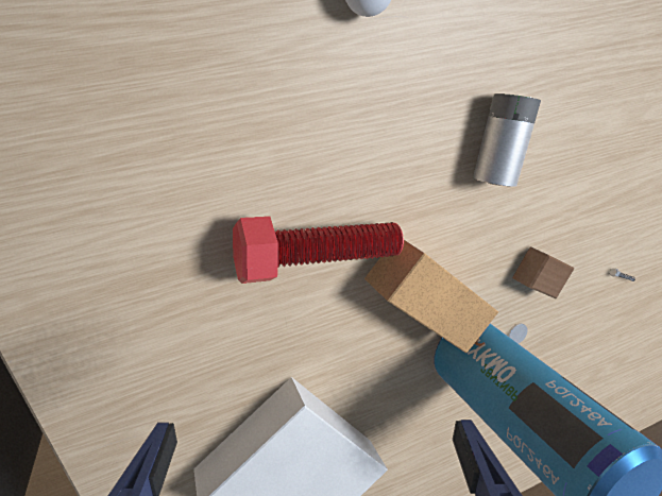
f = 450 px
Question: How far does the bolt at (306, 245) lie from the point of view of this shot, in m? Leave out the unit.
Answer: 0.231

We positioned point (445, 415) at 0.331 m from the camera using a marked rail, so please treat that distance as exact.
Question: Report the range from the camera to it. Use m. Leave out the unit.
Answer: 0.331

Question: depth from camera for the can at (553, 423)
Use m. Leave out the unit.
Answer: 0.219

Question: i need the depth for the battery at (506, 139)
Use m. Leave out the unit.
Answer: 0.238

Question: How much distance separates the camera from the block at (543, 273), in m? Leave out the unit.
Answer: 0.29

